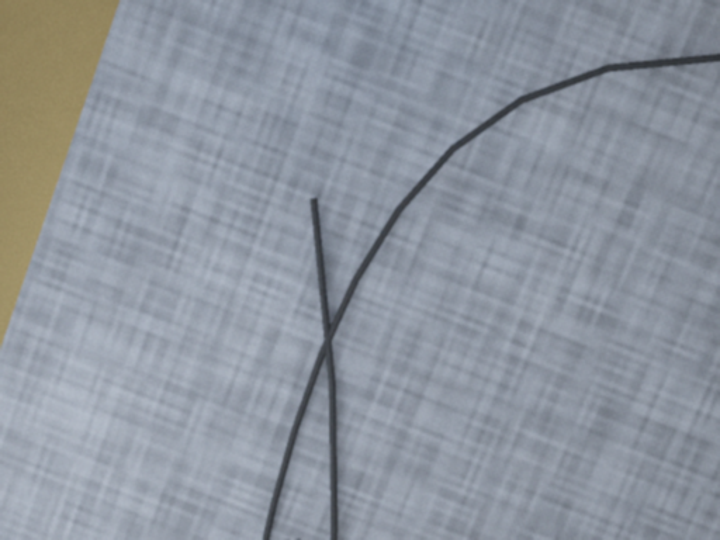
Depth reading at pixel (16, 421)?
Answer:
0.26 metres
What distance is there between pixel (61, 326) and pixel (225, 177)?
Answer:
0.102 metres
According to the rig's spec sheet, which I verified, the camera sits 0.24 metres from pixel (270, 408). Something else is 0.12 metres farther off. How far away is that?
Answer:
0.36 metres
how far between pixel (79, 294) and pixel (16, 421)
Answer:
0.062 metres
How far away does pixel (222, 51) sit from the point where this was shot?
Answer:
0.231 metres
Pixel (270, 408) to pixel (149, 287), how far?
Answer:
0.072 metres
